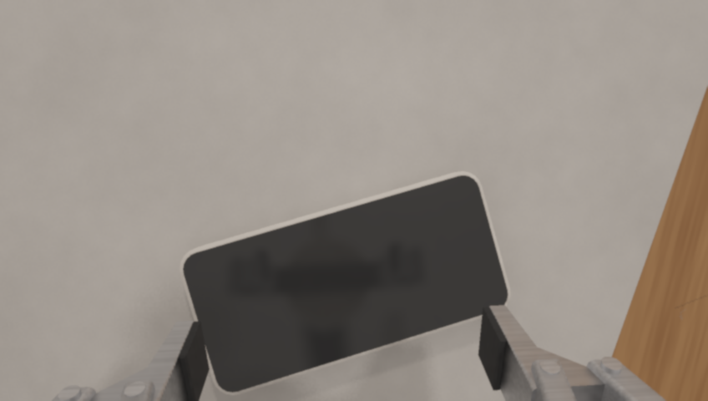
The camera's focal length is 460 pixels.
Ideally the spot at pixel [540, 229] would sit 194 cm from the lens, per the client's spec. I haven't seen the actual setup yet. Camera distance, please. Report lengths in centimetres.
about 23.8 centimeters

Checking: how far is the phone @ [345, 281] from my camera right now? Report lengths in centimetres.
about 22.3 centimeters

